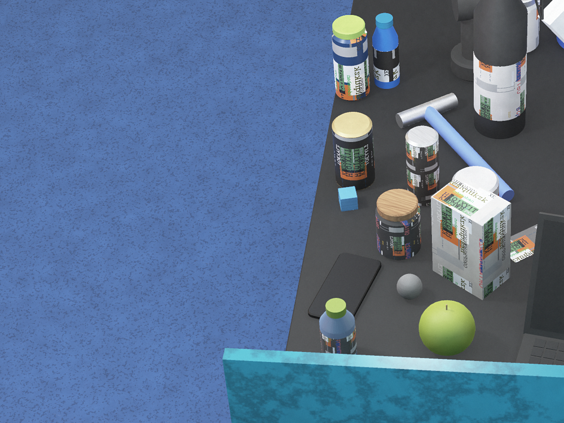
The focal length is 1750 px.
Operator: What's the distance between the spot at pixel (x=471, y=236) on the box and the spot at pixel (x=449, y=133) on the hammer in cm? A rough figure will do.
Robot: 38
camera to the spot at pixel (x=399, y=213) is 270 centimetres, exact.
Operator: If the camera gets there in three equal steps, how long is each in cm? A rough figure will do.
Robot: 90
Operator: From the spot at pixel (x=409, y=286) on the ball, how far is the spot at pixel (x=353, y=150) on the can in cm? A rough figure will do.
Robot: 28
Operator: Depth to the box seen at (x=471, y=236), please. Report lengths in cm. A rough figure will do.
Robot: 261
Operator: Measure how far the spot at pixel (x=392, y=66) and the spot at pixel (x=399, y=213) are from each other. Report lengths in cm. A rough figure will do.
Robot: 44
